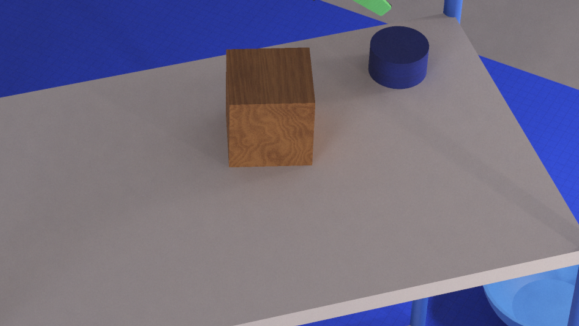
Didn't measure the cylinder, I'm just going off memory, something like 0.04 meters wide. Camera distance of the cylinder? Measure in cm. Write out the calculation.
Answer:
Physical size ≈ 3.8 cm
Opposite edges: (369, 54), (427, 60)
Apparent size = √((427 − 369)² + (60 − 54)²) = 58 px
Focal length ≈ 1980 px
Depth = focal length × physical size ÷ apparent size = 1980 × 3.8 ÷ 58 = 129.7 cm
